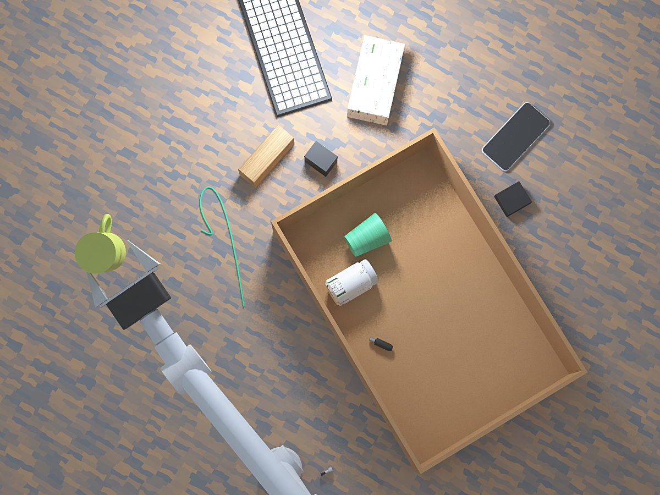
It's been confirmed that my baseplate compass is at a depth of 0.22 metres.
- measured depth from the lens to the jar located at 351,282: 2.33 metres
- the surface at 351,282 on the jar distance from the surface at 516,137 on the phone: 0.5 metres
